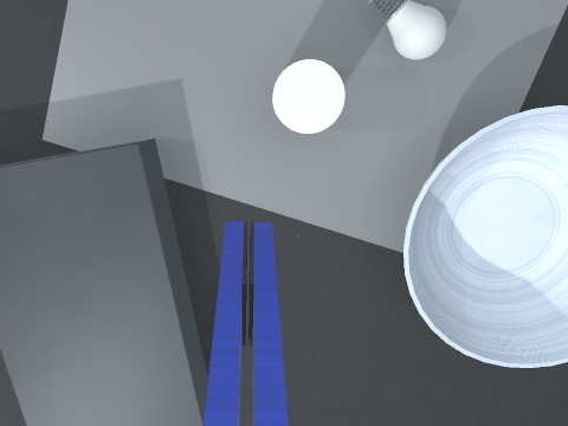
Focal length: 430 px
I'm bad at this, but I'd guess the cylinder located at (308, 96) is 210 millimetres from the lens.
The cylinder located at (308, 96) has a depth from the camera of 233 millimetres.
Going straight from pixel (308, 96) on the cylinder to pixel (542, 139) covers 161 millimetres.
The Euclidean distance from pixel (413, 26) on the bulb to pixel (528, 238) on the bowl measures 171 millimetres.
